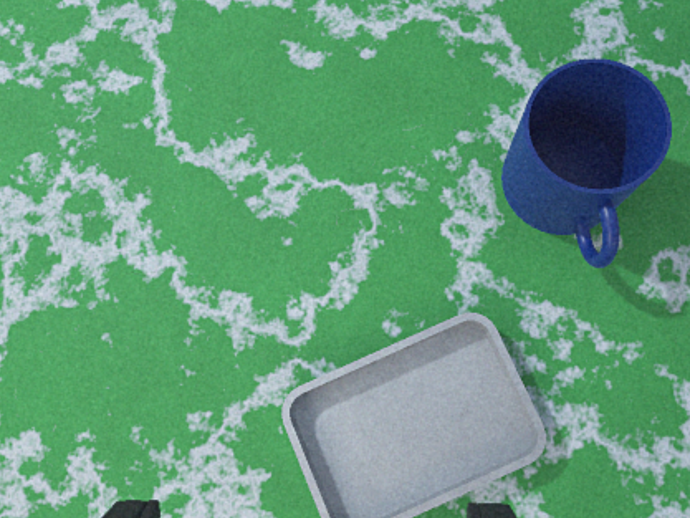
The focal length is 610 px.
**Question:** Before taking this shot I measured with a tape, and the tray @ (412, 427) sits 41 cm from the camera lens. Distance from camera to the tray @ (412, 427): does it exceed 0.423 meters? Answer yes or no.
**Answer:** No

